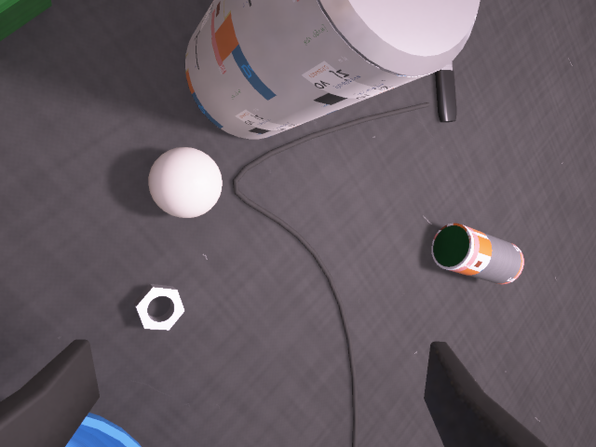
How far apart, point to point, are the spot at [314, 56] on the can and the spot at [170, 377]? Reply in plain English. 0.167 metres or so.
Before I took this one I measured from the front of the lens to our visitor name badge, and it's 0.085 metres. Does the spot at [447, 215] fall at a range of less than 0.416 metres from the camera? yes
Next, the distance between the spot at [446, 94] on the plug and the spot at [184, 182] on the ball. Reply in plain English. They're about 0.203 metres apart.
